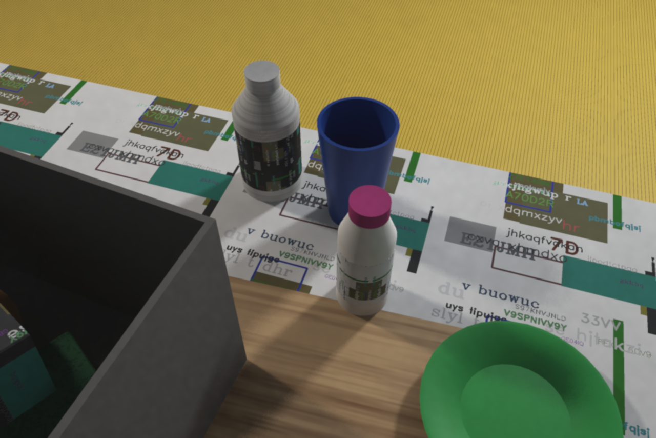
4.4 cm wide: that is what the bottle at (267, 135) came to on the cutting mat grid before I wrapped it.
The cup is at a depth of 35.6 cm.
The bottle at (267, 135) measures 4.4 cm across.
